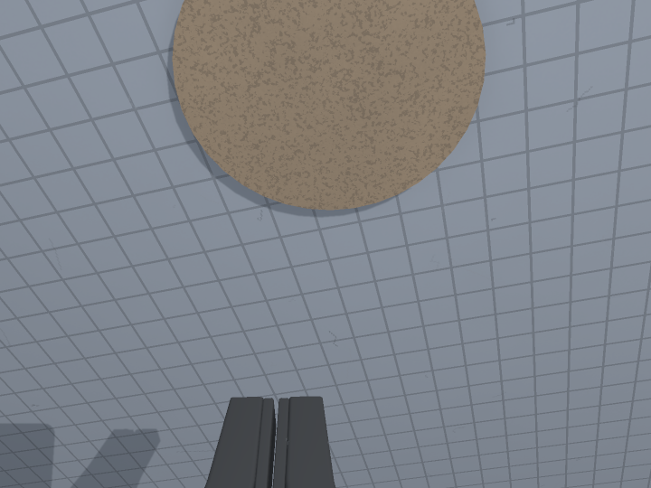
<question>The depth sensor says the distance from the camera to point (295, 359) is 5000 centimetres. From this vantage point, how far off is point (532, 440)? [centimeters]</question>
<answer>About 28.6 centimetres</answer>
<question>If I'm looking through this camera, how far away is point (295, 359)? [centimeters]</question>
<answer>It looks closer to 24.9 centimetres, so I'd double-check that 5000 centimetres.</answer>
